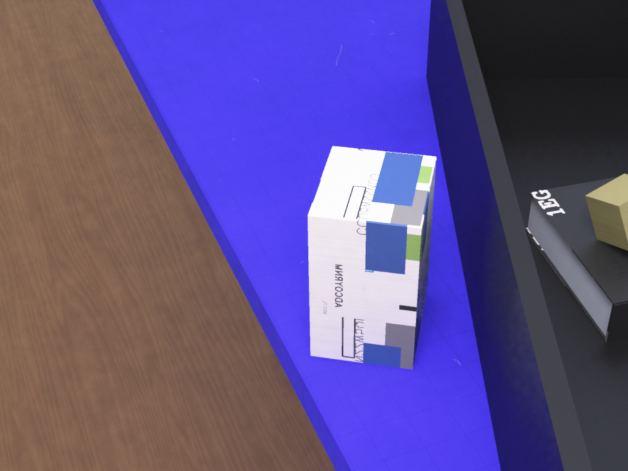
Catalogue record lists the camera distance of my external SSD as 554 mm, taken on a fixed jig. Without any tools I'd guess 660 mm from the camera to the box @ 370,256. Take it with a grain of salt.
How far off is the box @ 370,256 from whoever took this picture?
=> ~604 mm
